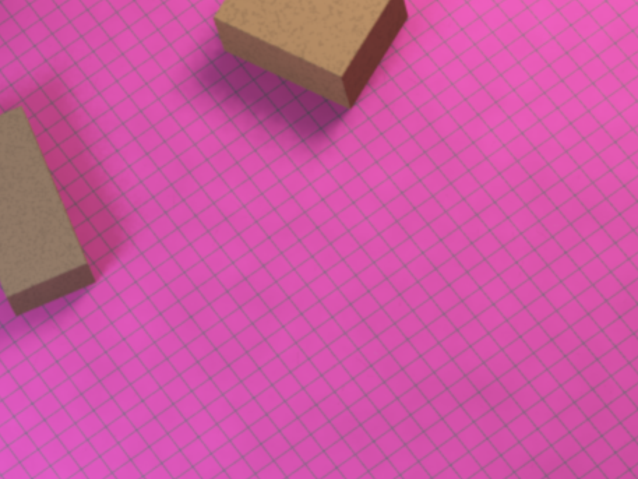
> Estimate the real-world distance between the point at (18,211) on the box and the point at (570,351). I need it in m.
0.48 meters
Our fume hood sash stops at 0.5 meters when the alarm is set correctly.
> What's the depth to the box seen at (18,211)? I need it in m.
The depth is 3.45 meters.
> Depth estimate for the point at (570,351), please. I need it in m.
It's 3.37 meters away.
